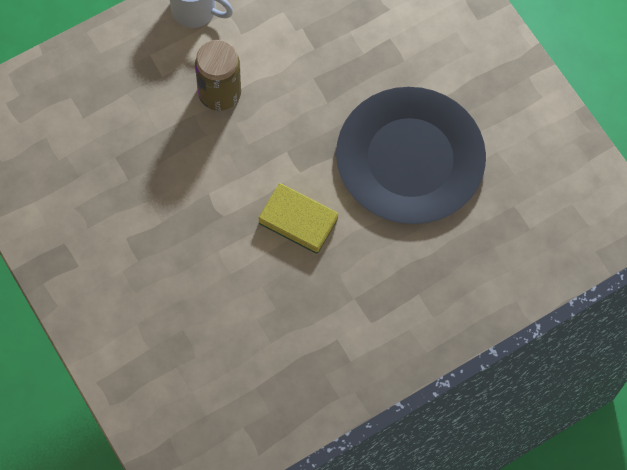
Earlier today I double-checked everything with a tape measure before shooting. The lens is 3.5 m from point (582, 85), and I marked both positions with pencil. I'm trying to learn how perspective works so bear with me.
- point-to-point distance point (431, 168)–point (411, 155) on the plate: 0.04 m
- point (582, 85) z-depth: 3.5 m
